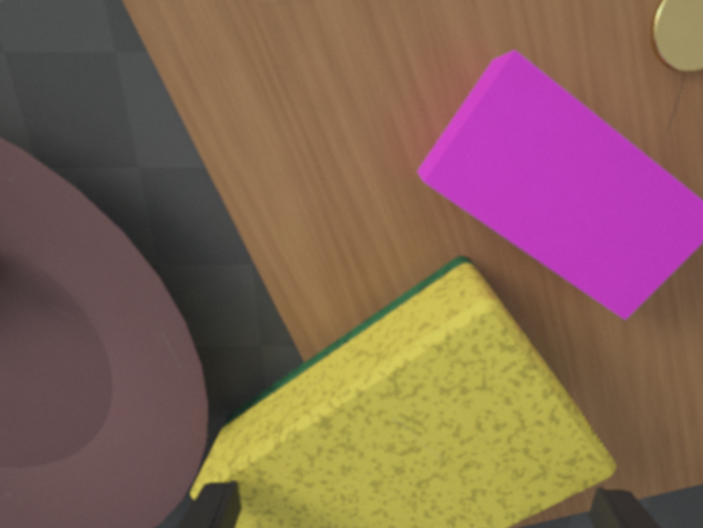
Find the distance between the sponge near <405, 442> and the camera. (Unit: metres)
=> About 0.104 m.
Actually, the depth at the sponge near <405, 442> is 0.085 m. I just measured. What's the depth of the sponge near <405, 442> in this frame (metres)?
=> 0.085 m.
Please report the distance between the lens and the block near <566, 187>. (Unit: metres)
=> That's 0.078 m.
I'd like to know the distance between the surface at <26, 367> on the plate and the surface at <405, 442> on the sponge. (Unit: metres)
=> It comes to 0.102 m.
